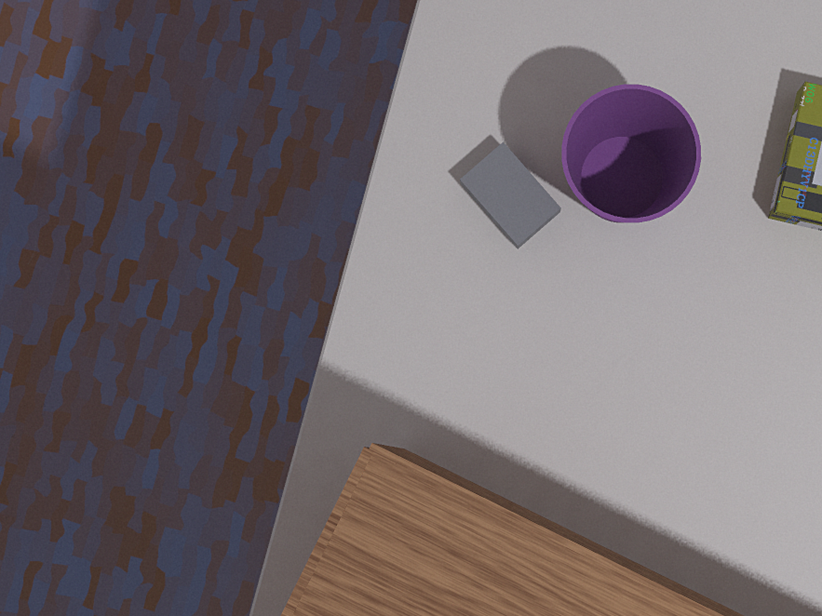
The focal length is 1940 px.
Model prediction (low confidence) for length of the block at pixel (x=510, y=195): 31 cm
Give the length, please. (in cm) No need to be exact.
Approximately 6 cm.
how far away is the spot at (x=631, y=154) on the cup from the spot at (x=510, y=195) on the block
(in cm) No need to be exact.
Approximately 9 cm.
